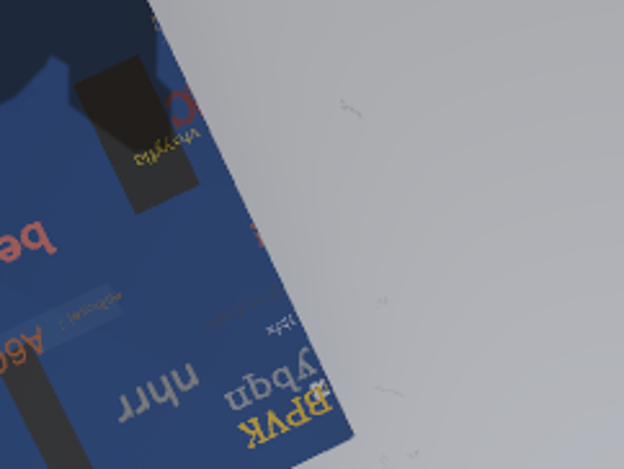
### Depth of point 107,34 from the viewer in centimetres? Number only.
26

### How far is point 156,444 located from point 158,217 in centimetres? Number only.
5

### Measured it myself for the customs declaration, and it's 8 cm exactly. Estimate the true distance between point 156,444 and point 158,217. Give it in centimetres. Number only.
8

